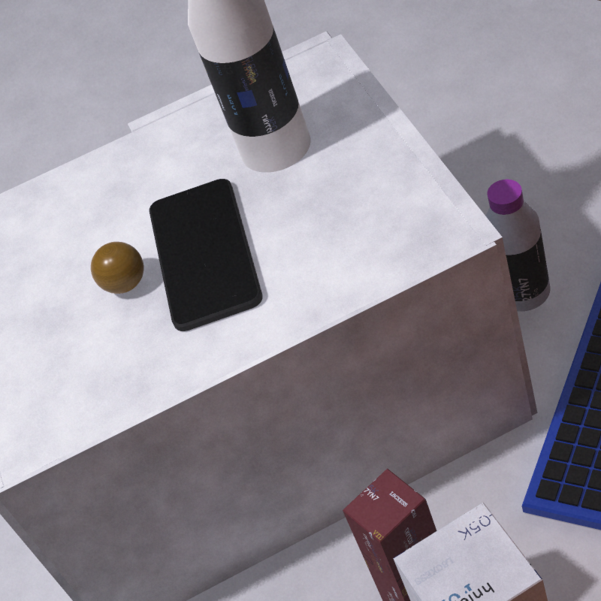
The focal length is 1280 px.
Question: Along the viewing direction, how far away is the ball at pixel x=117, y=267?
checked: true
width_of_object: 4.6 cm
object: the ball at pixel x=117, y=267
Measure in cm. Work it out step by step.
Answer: Real size = 4.6 cm (from the question)
Opposite edges: (98, 286), (135, 249)
Size in pixels = √((135 − 98)² + (286 − 249)²) = 52 px
Depth = focal length × real size ÷ size in pixels = 1280 × 4.6 ÷ 52 = 113.2 cm
